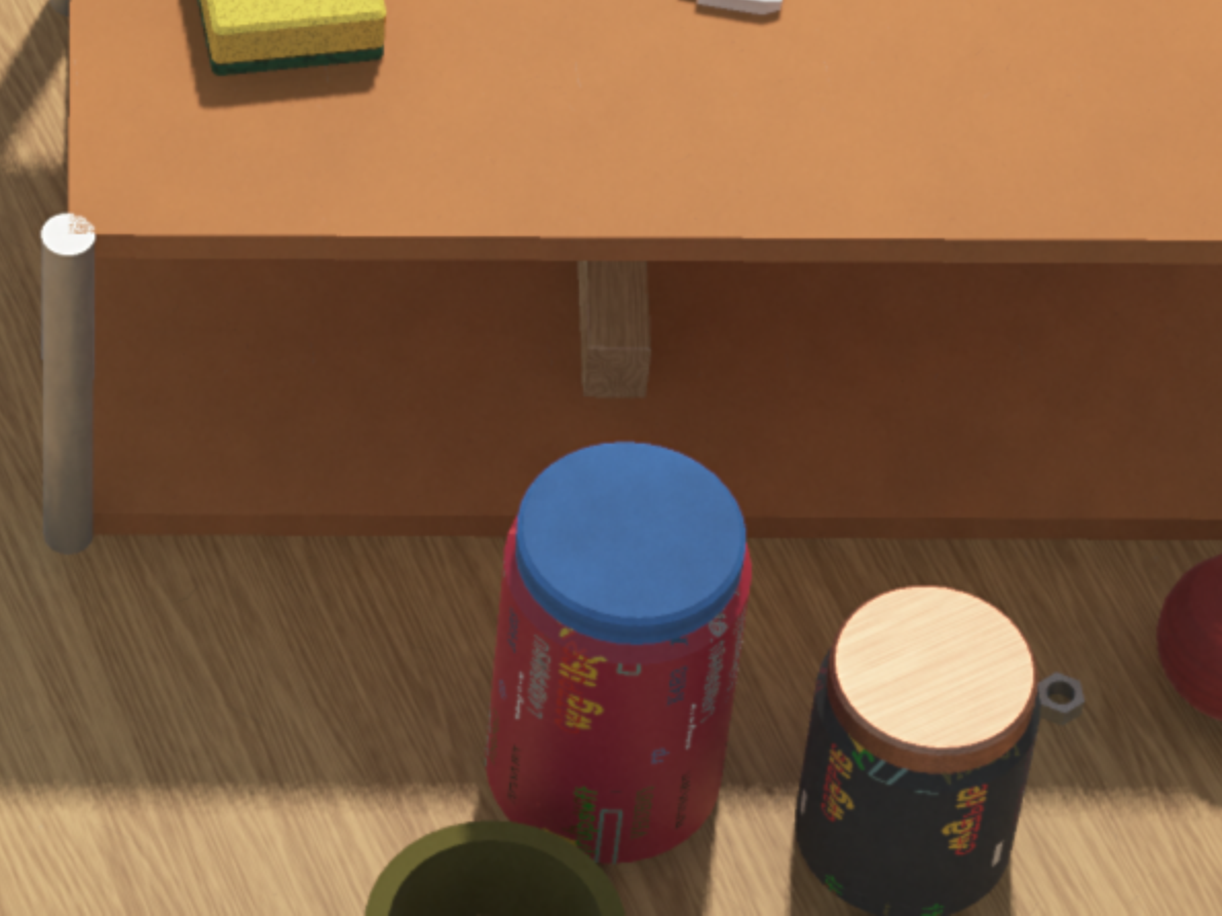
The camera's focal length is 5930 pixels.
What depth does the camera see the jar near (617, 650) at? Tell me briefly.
6.7ft, roughly.
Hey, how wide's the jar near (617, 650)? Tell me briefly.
roughly 0.3ft
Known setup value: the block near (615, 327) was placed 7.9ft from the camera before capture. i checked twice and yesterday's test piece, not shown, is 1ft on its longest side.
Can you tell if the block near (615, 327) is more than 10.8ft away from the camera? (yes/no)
no
